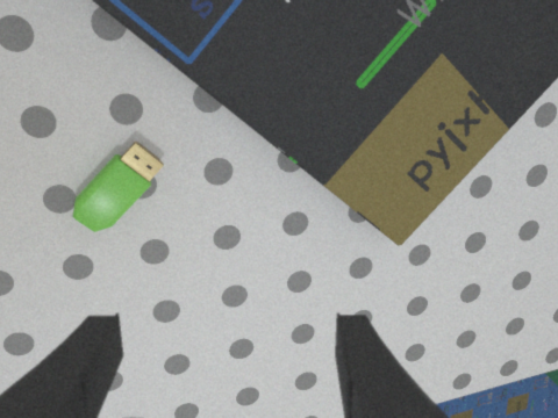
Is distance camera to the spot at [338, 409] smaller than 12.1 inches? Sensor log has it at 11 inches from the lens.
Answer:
yes
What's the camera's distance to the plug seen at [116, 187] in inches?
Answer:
7.7 inches
